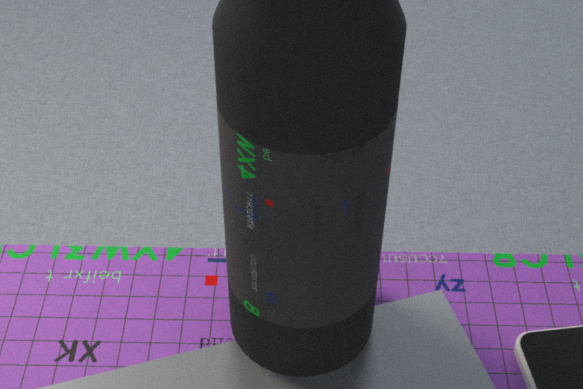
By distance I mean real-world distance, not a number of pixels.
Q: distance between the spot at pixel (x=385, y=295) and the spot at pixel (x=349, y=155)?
0.158 metres.
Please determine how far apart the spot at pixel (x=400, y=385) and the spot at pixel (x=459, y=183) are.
1.5 metres.
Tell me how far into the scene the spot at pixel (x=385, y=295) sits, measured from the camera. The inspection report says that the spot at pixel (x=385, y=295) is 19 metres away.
Roughly 0.495 metres. The 19 metres figure must have the wrong number or unit.
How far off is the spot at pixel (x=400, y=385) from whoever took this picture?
0.453 metres.
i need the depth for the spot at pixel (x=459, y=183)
1.917 metres.
